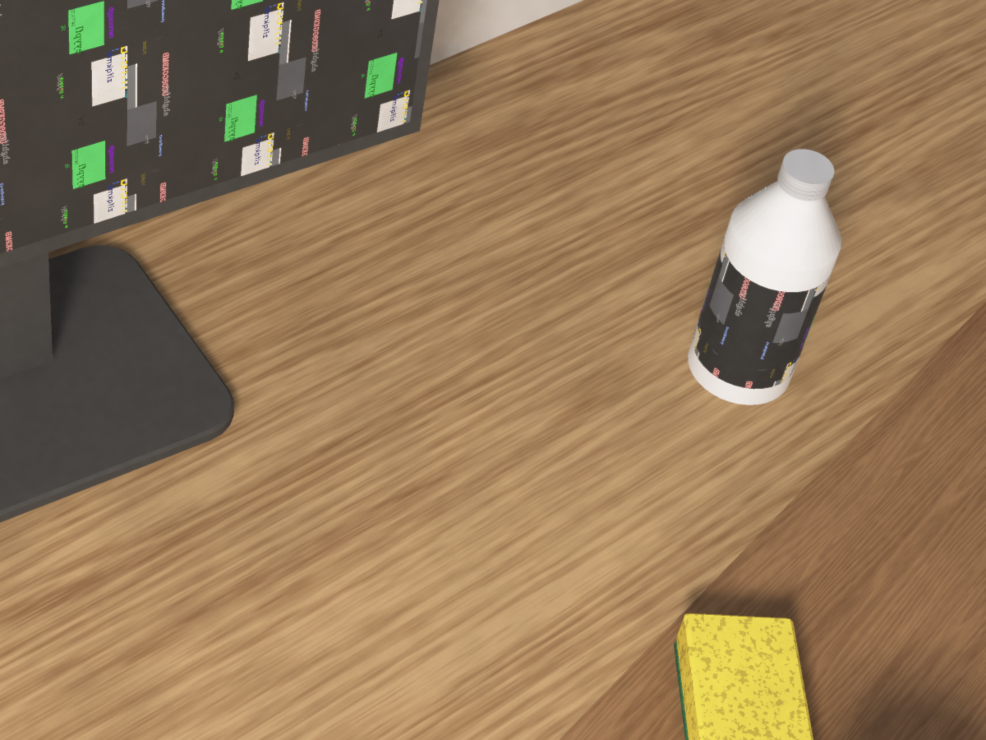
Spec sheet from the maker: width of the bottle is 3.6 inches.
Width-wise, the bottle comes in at 3.6 inches.
